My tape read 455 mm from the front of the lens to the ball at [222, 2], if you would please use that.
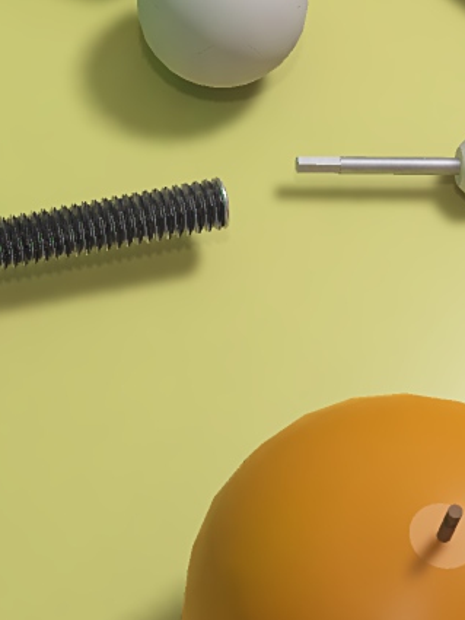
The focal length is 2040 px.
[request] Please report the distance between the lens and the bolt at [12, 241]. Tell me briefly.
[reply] 439 mm.
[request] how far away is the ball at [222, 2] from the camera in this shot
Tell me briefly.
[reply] Using the given value, 455 mm.
